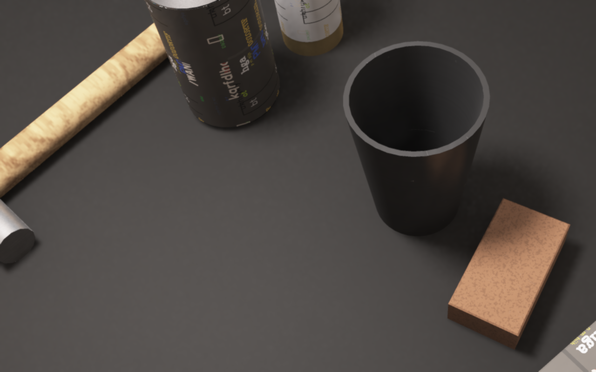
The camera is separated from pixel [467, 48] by 22 inches.
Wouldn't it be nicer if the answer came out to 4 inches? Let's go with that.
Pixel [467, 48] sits 22 inches from the camera.
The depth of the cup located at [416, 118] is 18 inches.
